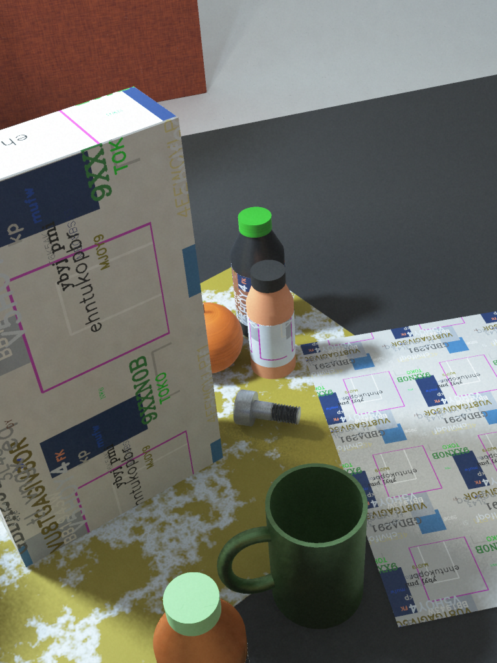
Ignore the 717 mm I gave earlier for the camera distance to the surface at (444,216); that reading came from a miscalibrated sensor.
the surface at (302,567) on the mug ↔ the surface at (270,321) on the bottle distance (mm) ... 245
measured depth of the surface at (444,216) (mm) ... 923
